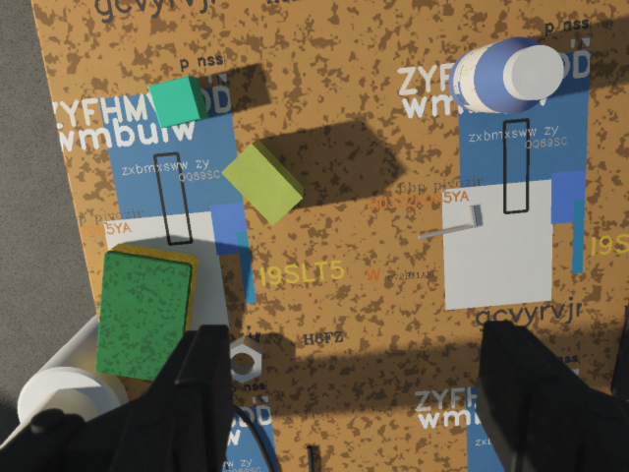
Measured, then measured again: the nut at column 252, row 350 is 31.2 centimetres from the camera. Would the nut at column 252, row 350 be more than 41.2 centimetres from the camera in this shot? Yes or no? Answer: no
